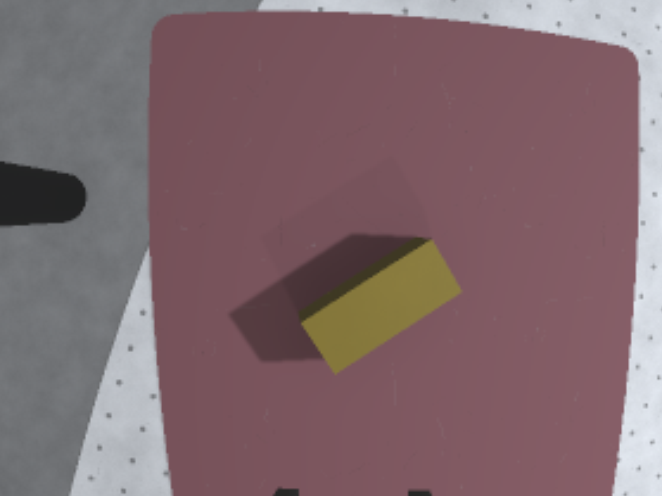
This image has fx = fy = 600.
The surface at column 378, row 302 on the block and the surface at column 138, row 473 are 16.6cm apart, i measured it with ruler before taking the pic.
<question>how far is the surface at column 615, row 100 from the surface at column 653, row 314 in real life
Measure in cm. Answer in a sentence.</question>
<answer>Taking depth into account, the surface at column 653, row 314 and the surface at column 615, row 100 are 13.5cm apart.</answer>
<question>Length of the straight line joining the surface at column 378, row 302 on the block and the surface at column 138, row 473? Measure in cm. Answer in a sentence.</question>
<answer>Taking depth into account, the surface at column 378, row 302 on the block and the surface at column 138, row 473 are 16.6cm apart.</answer>
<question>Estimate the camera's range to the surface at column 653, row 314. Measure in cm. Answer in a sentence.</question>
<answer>The camera is separated from the surface at column 653, row 314 by 33.7cm.</answer>
